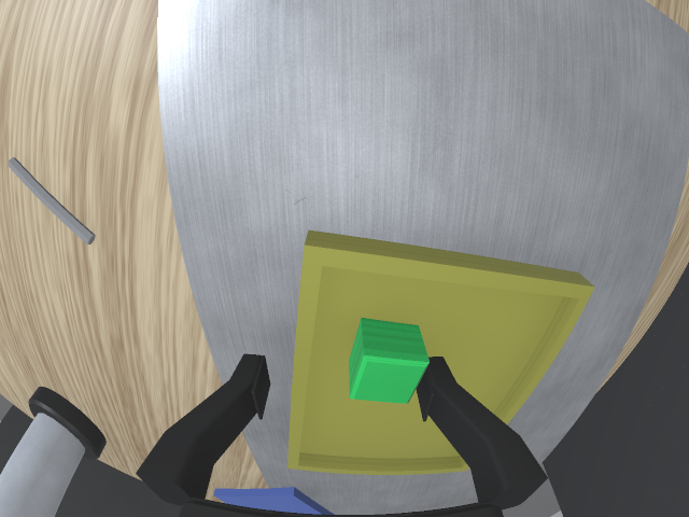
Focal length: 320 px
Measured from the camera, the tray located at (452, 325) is 130 millimeters away.
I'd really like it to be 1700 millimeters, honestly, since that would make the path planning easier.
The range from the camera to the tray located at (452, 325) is 130 millimeters.
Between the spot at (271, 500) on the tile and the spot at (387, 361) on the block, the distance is 223 millimeters.
